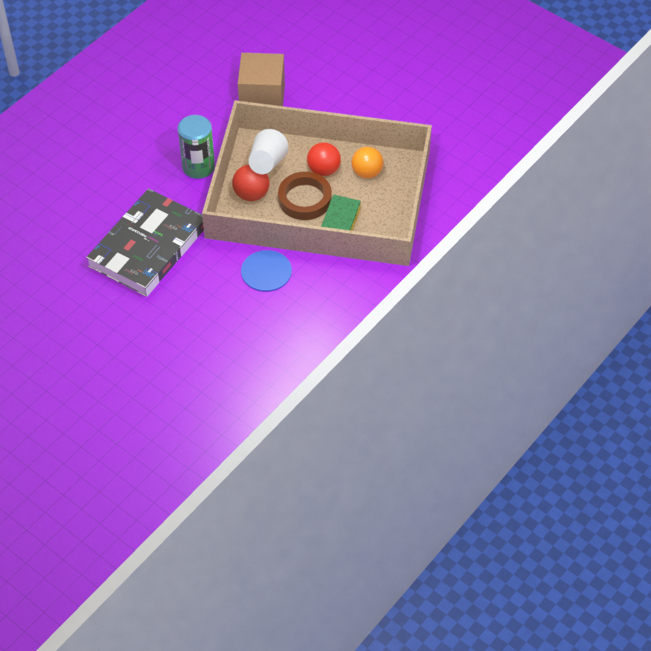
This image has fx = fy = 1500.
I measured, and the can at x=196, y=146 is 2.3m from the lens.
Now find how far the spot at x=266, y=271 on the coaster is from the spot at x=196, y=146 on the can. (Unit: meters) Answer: about 0.2m
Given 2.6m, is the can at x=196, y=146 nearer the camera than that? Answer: yes
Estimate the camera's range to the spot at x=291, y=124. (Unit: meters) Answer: about 2.4m
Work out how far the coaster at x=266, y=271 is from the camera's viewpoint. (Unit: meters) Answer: about 2.3m
